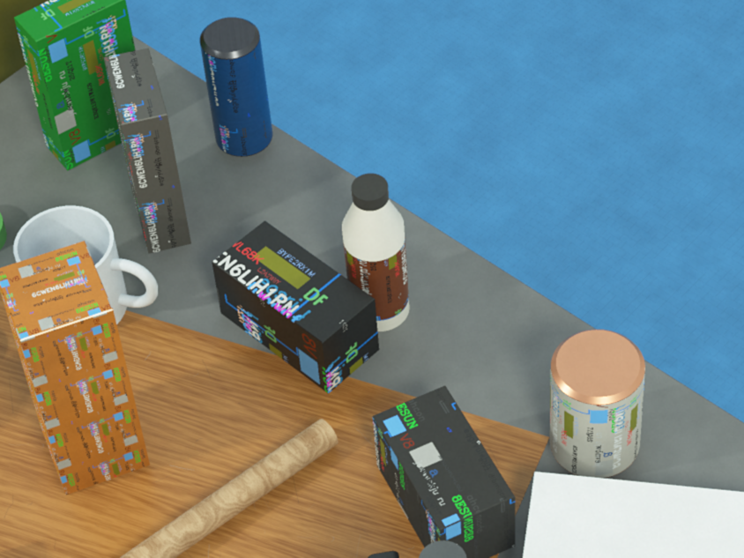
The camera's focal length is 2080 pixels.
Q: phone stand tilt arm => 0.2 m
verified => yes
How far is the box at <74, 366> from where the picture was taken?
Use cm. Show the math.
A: Real size ≈ 7.3 cm
Opposite edges: (28, 381), (122, 353)
Apparent size = √((122 - 28)² + (381 - 353)²) = 98 px
Distance from the camera = focal length × real size / apparent size = 2080 × 7.3 / 98 = 154.9 cm
